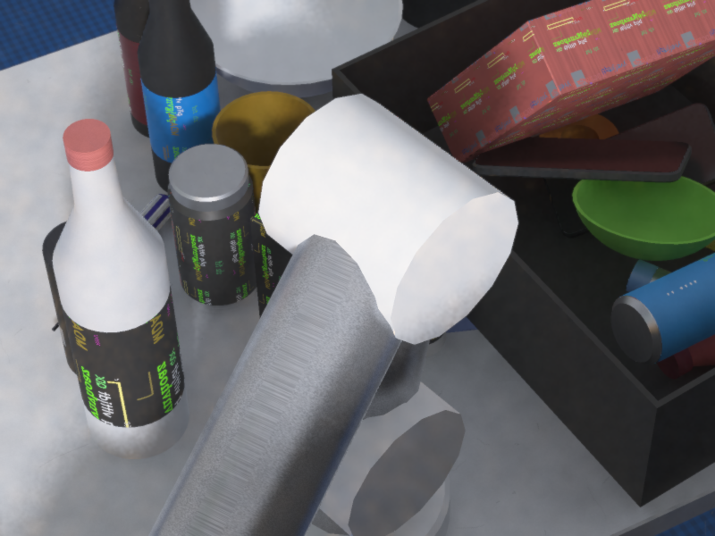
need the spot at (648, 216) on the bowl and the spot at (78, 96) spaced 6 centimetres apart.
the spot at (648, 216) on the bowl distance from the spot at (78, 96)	52 centimetres
